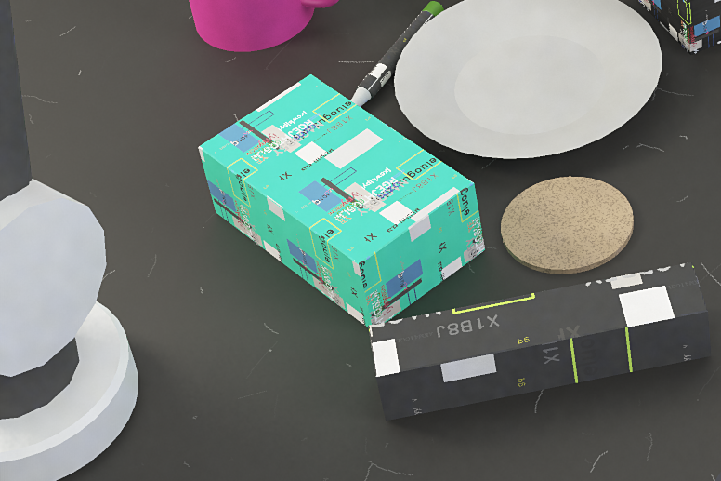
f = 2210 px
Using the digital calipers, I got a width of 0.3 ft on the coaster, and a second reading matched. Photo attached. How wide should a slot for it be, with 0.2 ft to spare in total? 0.5 ft
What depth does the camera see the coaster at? 5 ft
